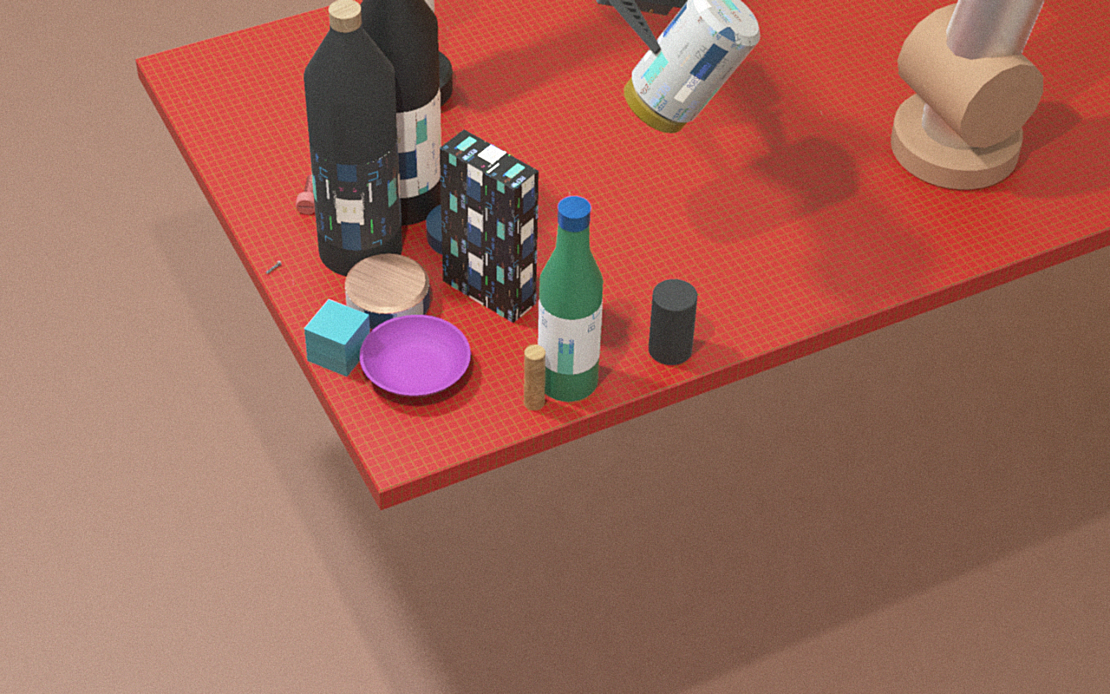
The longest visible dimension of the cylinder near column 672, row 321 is 0.3 ft.
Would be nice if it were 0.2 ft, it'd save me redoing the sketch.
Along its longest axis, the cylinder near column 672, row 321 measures 0.3 ft.
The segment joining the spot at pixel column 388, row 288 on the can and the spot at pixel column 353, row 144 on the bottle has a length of 0.5 ft.
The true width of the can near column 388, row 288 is 0.3 ft.
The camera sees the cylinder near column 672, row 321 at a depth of 6.5 ft.
